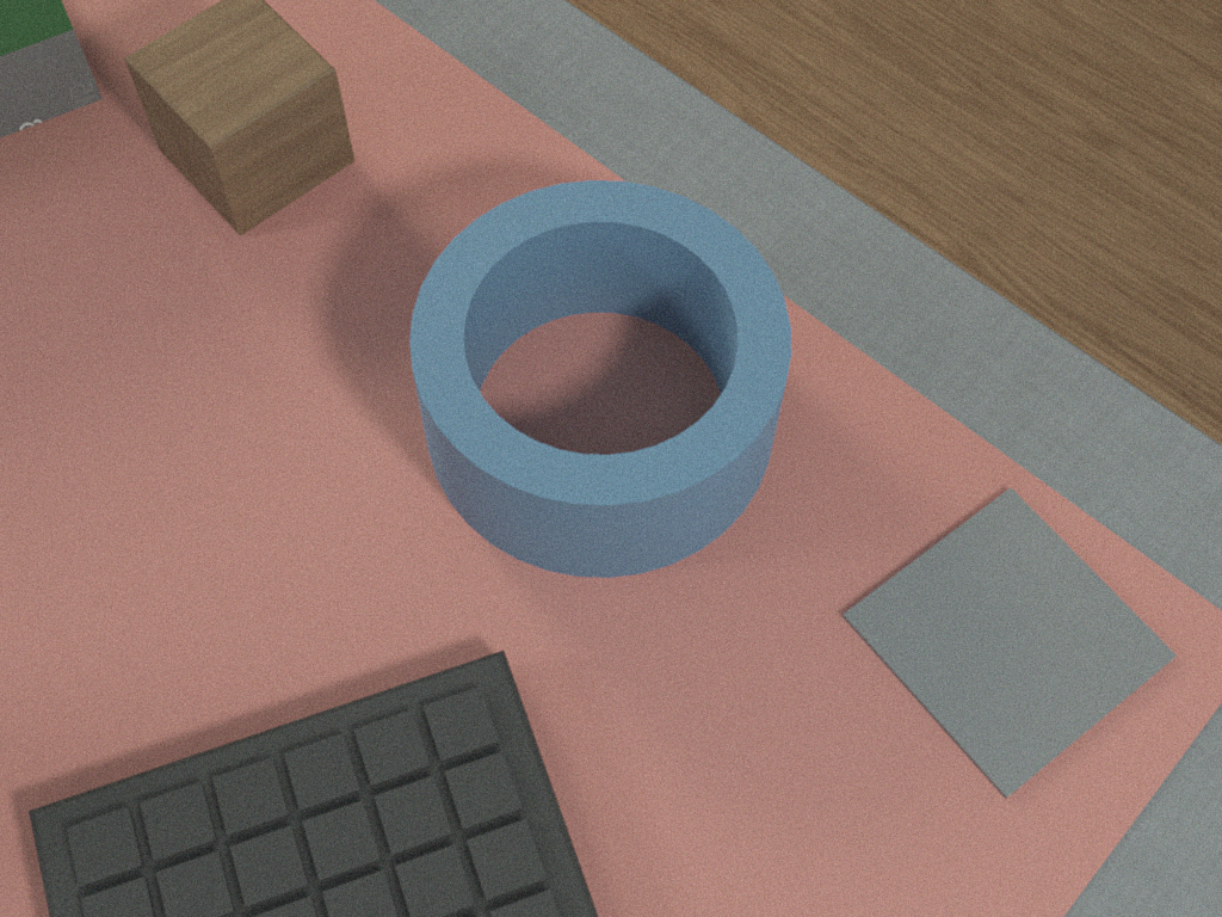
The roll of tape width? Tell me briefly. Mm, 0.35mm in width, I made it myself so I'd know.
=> That 0.35mm doesn't fit this picture. I'd estimate 103mm.
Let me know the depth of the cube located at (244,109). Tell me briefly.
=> I'd estimate 472mm.
